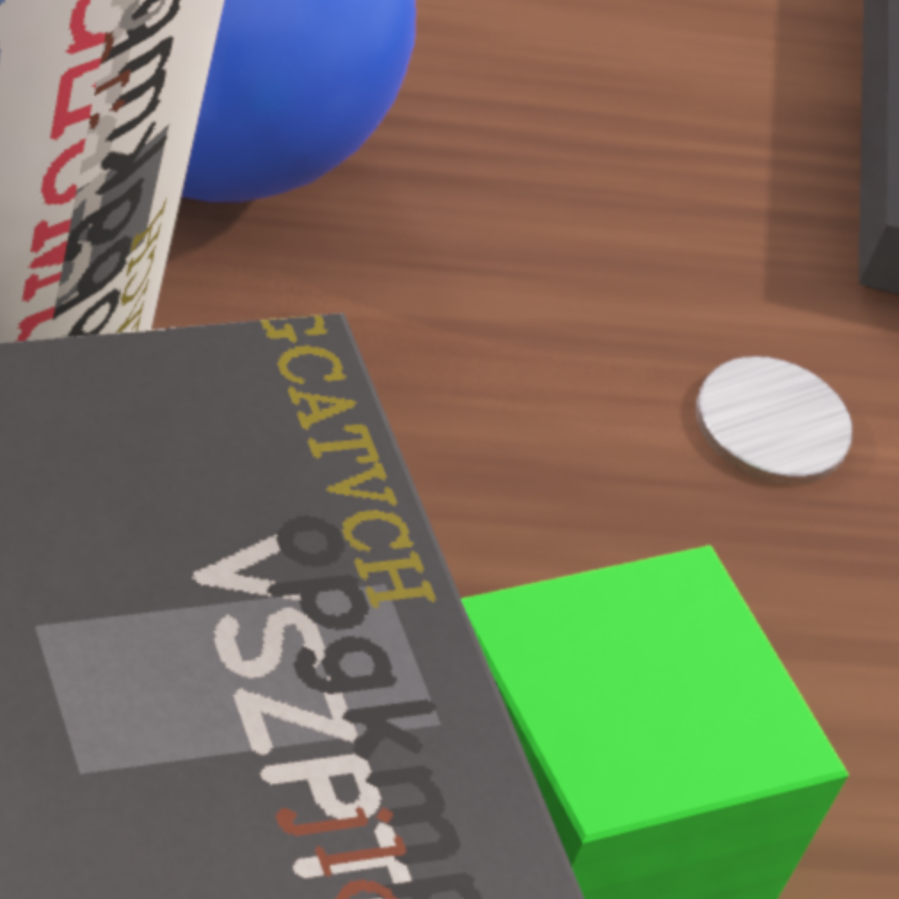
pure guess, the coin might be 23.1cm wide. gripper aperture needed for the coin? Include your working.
Distance from the camera ≈ 34.6 cm
Edge pixels: (704, 386), (844, 456)
Span in the image = √((844 - 704)² + (456 - 386)²) = 157 px
Focal length ≈ 3010 px
Physical span = distance from the camera × span in the image / focal length = 34.6 × 157 / 3010 = 1.8 cm
